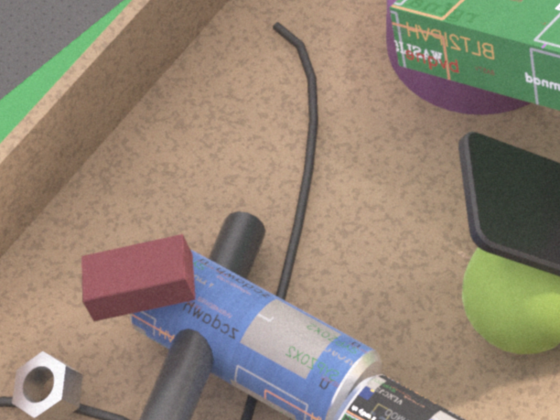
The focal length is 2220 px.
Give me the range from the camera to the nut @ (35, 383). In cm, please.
120.1 centimeters
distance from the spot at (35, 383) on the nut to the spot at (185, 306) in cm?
9.4 centimeters
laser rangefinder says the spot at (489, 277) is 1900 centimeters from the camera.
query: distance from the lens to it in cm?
1900 centimeters can't be right. It looks like about 117.1 centimeters.
